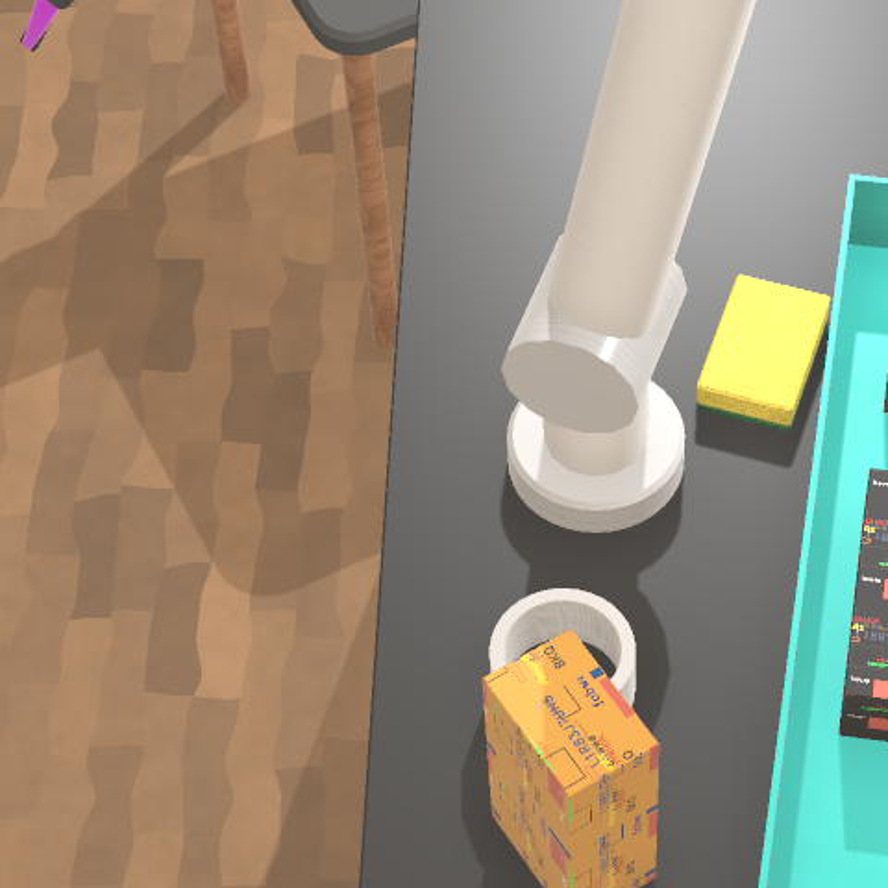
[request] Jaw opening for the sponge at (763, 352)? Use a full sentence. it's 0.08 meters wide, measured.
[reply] The physical width of the sponge at (763, 352) comes out to 0.08 meters.
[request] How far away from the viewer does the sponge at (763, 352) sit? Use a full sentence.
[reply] The sponge at (763, 352) has a depth from the camera of 2.26 meters.
